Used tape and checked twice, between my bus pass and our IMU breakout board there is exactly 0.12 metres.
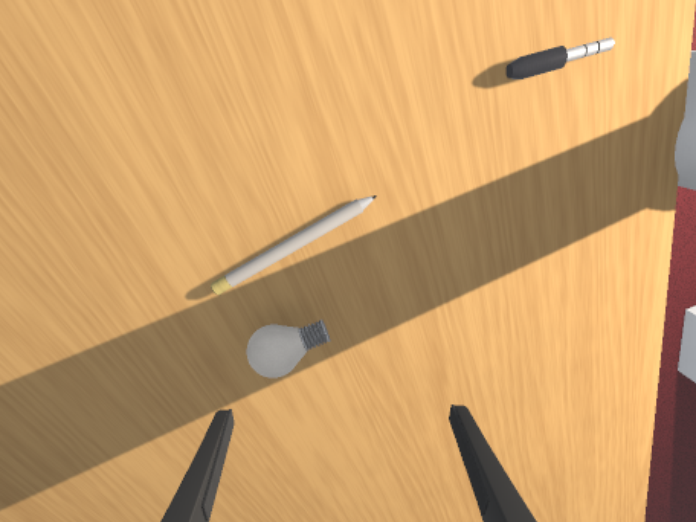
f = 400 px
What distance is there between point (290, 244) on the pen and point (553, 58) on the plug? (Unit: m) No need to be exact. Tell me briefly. Just about 0.18 metres.
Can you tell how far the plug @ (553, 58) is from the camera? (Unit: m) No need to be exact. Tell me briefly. Depth: 0.23 metres.
